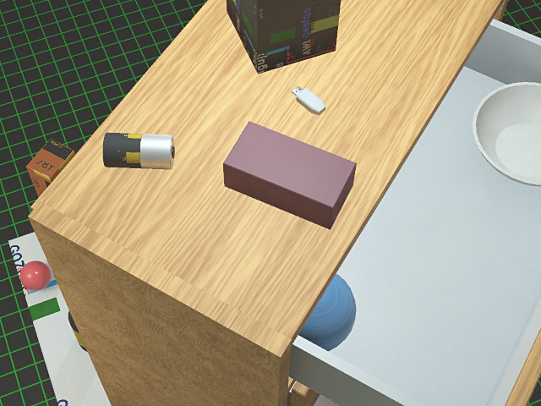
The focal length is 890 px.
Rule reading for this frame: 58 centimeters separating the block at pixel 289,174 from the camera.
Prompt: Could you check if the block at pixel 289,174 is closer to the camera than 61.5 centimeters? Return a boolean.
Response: true

